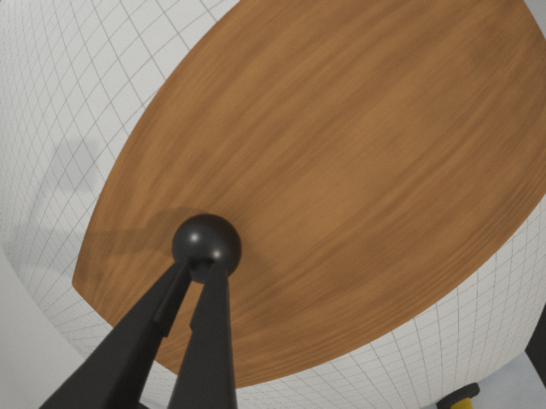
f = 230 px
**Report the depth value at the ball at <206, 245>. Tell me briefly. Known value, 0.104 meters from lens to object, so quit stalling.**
No need to estimate: it's 0.104 meters.

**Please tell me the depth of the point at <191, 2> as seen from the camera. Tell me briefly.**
0.091 meters.

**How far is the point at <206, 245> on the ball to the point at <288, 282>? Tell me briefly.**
I get 0.069 meters.

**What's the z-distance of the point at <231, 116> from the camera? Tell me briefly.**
That's 0.115 meters.

